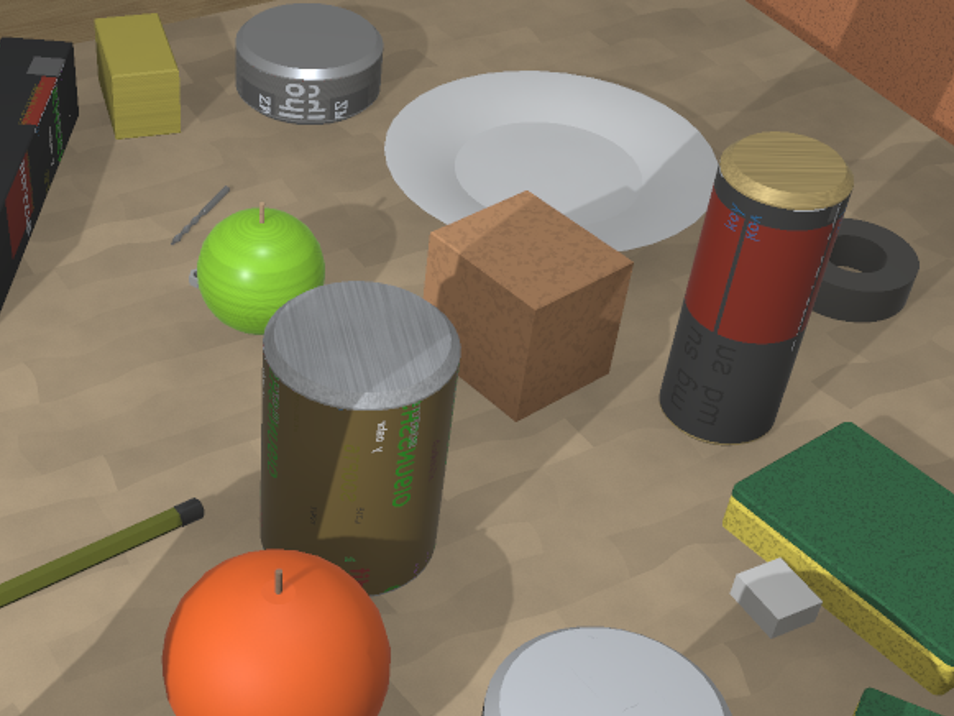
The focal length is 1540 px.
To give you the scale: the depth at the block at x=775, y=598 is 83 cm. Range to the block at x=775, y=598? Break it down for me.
Distance from the camera ~ 83.0 cm (from the question)
No estimate is needed, so the answer is 83.0 cm.
